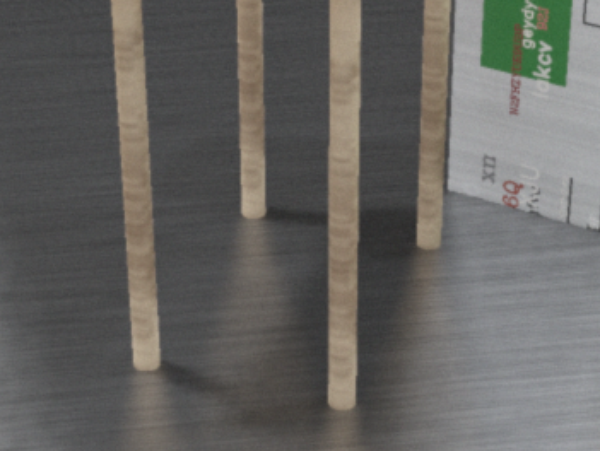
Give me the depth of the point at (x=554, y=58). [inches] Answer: 28.7in
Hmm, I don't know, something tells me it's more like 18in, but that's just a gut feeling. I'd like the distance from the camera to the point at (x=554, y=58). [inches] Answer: 28.7in
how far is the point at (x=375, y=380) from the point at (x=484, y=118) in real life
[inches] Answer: 5.4in
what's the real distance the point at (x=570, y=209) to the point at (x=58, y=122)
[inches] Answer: 8.9in
